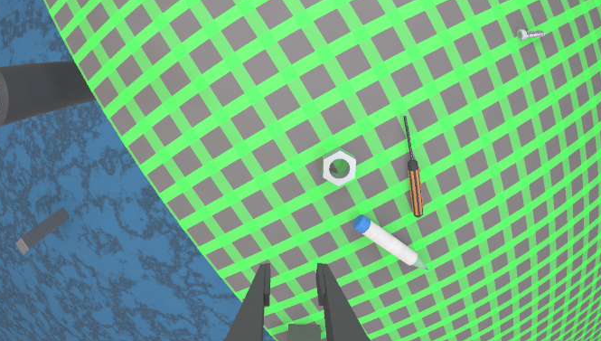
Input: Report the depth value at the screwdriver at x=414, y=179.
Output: 12.2 inches
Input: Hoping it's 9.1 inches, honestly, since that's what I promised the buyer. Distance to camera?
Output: 12.2 inches
